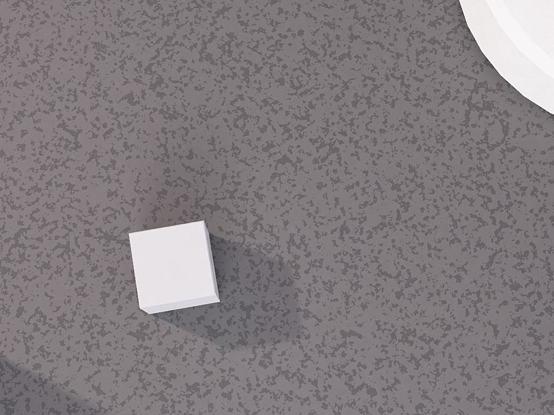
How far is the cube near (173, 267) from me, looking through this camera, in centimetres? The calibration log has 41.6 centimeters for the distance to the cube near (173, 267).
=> You said it's 41.6 centimeters.
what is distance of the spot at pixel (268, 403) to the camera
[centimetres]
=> That's 43.9 centimeters.
